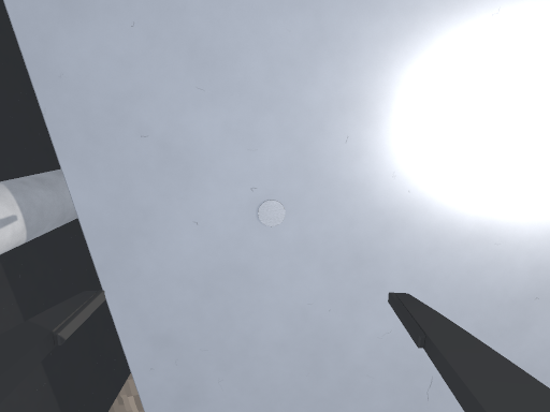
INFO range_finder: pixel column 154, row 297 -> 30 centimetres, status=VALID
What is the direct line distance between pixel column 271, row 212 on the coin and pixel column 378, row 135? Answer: 10.1 centimetres
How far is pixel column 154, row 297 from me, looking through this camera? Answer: 30 centimetres
